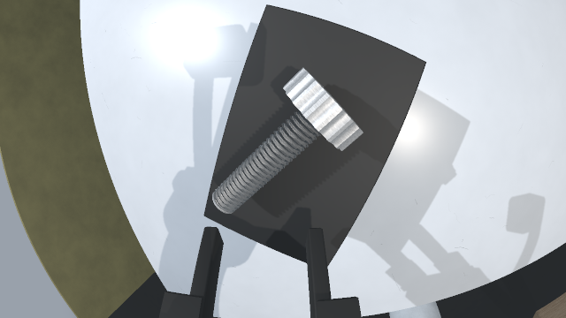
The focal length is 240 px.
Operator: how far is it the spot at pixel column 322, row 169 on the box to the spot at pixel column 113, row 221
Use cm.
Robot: 55.1
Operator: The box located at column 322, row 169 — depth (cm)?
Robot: 12.7
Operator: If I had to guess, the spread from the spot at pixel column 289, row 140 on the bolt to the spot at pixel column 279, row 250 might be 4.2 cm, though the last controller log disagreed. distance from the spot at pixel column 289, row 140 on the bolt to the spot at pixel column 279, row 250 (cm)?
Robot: 8.3
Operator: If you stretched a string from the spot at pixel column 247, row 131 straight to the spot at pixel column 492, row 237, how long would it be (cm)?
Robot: 28.8
